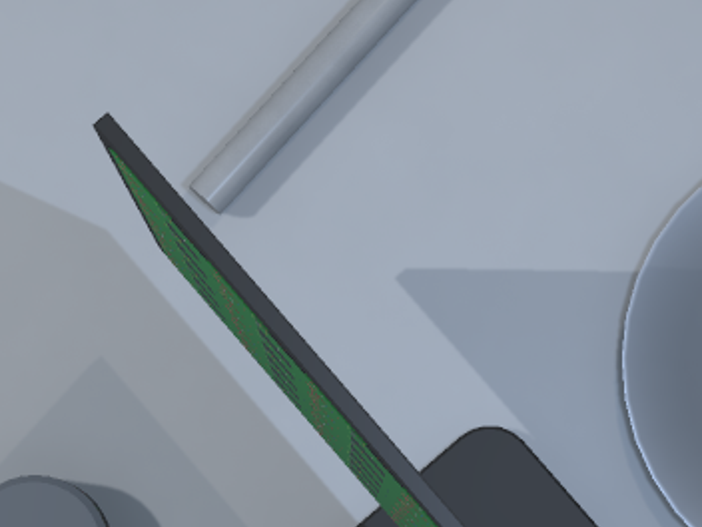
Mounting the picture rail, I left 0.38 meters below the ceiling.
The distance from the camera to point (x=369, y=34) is 1.44 meters.
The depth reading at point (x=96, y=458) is 1.43 meters.
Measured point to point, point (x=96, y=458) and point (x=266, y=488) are 0.1 meters apart.
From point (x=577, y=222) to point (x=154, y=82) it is 0.26 meters.
